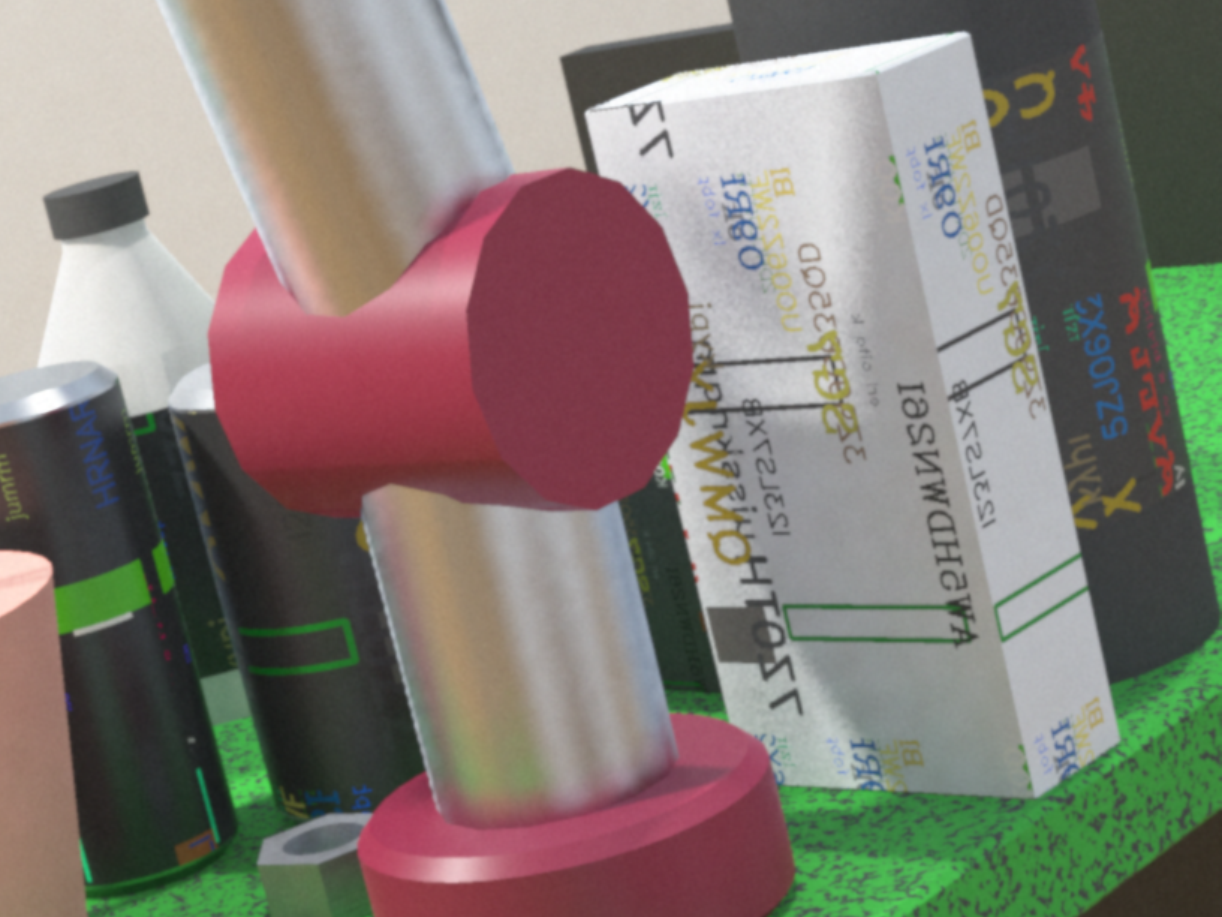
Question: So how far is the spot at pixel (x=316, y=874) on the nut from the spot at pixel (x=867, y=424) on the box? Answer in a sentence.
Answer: They're about 16.9 cm apart.

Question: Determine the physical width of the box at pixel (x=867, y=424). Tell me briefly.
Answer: Looks like 9.3 cm.

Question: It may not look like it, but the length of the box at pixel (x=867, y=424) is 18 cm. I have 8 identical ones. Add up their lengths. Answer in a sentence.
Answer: That comes to 144 cm.

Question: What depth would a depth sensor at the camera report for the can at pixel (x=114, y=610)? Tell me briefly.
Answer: 90.9 cm.

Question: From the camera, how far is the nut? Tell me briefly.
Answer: 85.6 cm.

